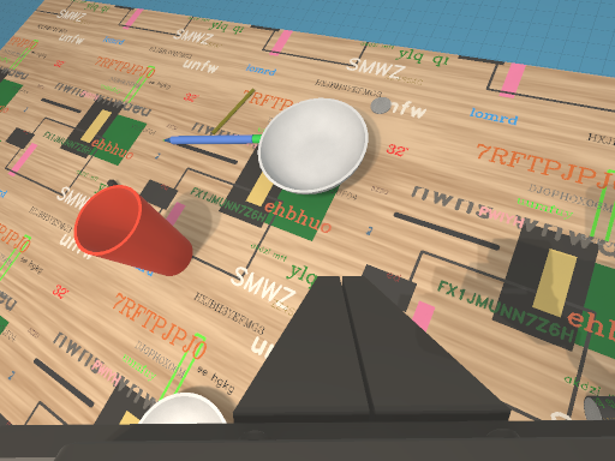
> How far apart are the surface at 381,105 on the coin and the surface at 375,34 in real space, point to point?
1065 mm
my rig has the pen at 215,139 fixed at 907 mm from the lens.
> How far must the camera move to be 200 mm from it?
707 mm
